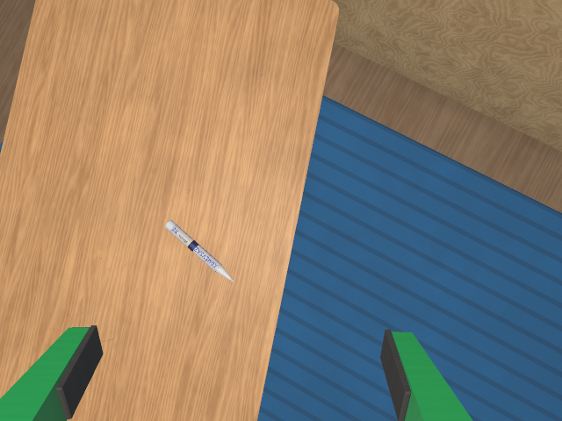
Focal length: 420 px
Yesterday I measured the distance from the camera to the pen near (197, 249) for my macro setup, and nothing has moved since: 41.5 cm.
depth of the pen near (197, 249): 41.5 cm
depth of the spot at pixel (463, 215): 40.4 cm
